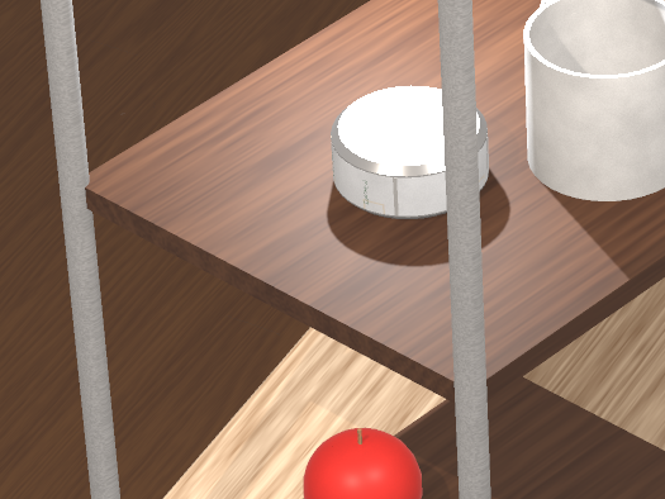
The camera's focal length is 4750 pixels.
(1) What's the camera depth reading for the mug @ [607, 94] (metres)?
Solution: The camera is 2.53 m from the mug @ [607, 94].
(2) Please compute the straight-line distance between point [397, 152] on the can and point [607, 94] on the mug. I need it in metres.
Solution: About 0.12 m.
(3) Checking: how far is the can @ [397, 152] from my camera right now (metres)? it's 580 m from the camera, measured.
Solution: Roughly 2.55 m. The 580 m figure must have the wrong number or unit.
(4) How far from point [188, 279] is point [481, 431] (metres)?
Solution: Just about 1.75 m.
